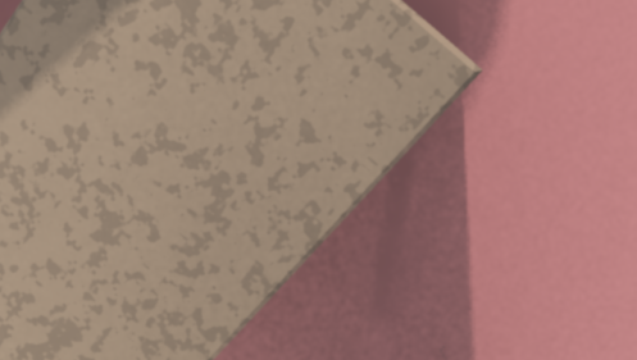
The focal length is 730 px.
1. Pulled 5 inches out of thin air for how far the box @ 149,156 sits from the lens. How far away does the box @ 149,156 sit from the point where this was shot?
4 inches.
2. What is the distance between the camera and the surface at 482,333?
5 inches.
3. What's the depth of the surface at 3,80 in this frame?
4 inches.
